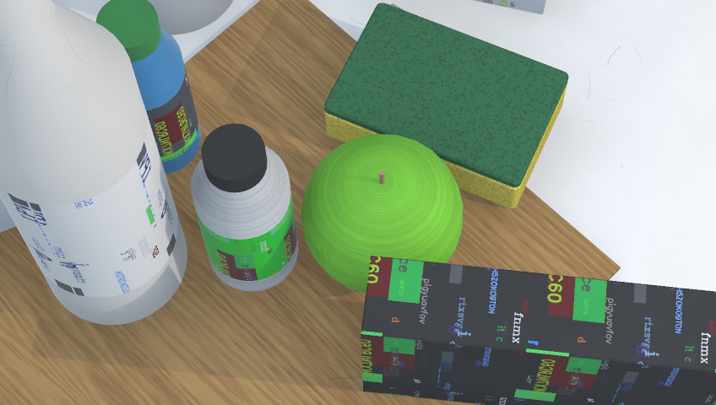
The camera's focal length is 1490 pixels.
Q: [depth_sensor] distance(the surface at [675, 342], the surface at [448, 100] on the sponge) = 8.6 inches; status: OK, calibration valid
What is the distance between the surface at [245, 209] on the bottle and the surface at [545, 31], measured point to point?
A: I get 10.8 inches.
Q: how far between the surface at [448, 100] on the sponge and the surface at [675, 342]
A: I get 8.6 inches.
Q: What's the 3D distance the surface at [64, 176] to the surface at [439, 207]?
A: It comes to 8.9 inches.
